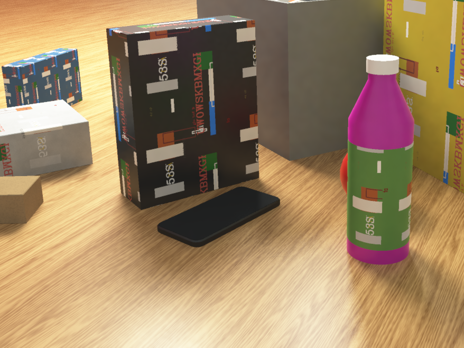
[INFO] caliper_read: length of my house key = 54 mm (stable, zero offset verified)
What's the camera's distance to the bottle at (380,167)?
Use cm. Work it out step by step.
True span ≈ 20.2 cm
Edges: (377, 264), (383, 54)
Apparent span = sqrt((383 - 377)^2 + (264 - 54)^2) = 210 px
Focal length ≈ 650 px
Distance = focal length * true span / apparent span = 650 * 20.2 / 210 = 62.5 cm
